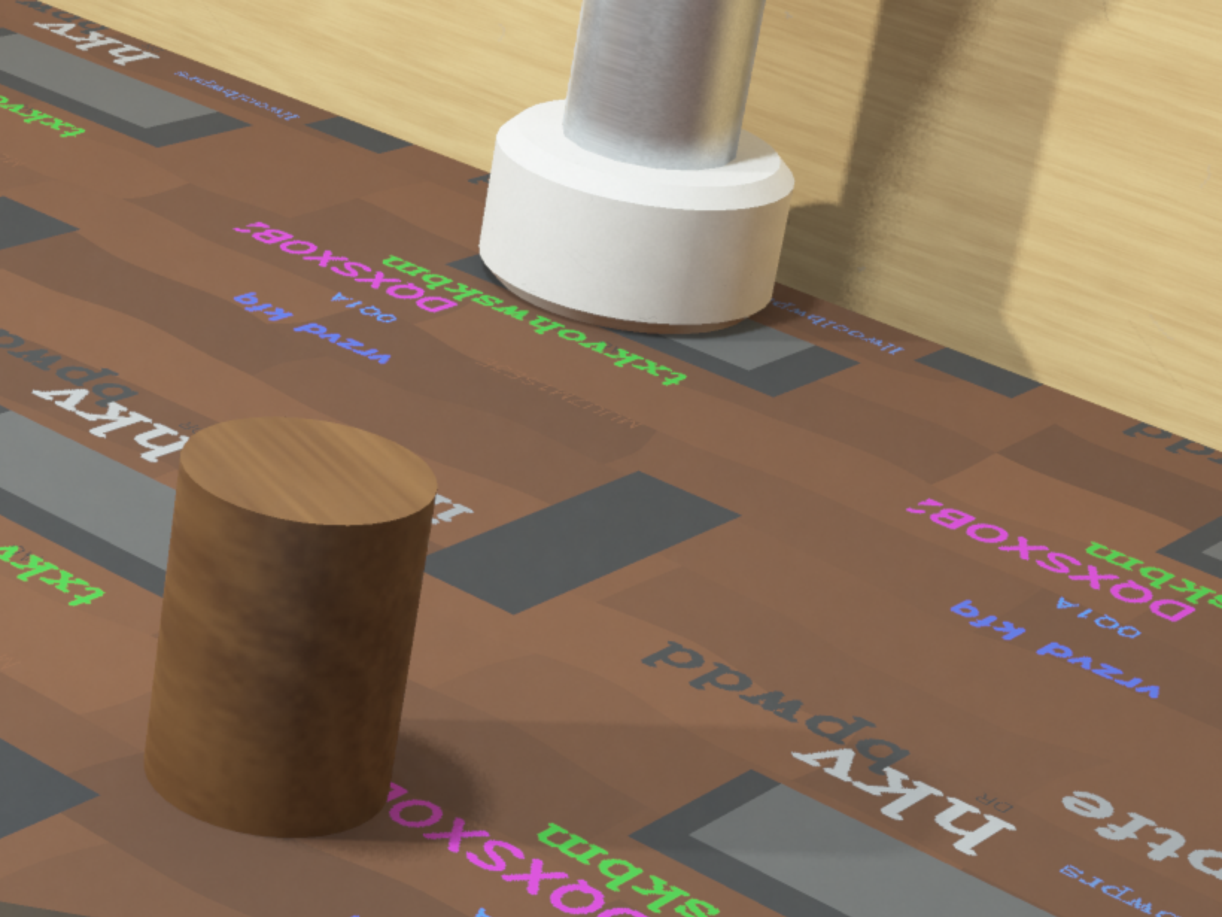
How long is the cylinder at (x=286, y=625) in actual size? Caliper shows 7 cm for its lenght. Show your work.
Actual size = 7.0 cm (given)
There's nothing to calculate: the length is 7.0 cm.
